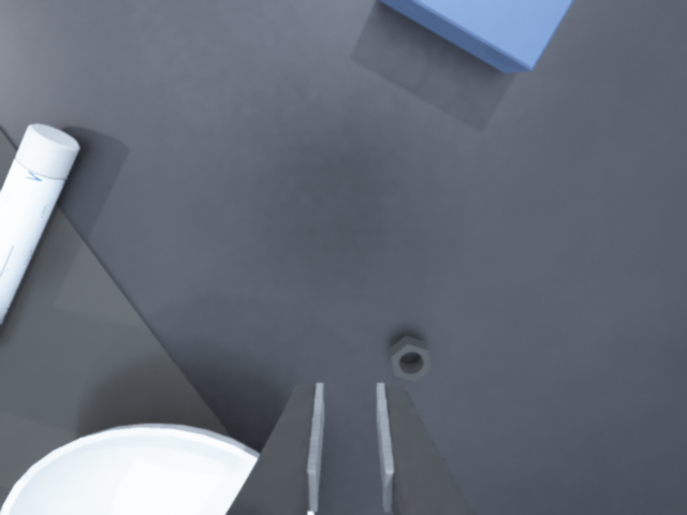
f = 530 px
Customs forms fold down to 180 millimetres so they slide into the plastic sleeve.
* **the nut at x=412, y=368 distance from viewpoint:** 237 millimetres
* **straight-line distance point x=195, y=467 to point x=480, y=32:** 220 millimetres
